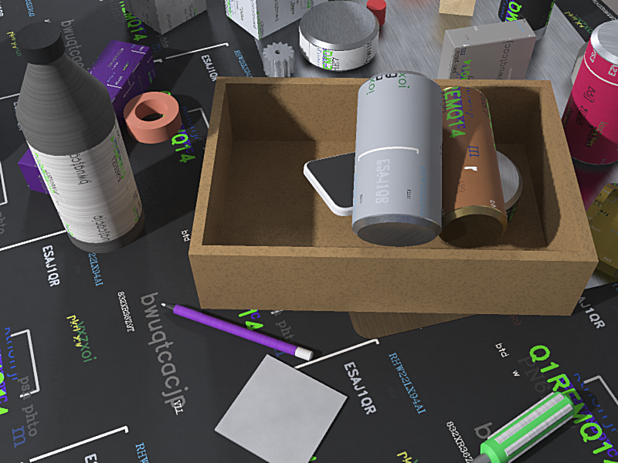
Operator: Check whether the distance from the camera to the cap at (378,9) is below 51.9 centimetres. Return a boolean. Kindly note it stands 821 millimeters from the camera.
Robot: False
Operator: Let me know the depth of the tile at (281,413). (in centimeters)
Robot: Around 54.8 centimetres
